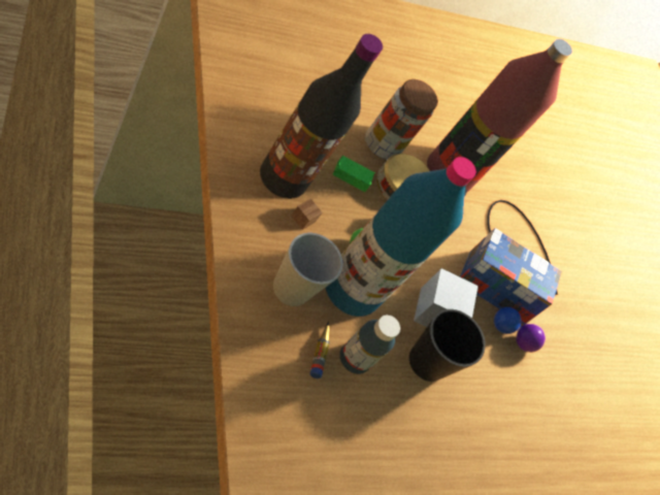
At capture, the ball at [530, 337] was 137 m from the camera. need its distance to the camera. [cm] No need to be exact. Roughly 137 cm. The 137 m figure must have the wrong number or unit.
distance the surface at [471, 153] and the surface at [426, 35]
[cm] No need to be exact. Approximately 34 cm
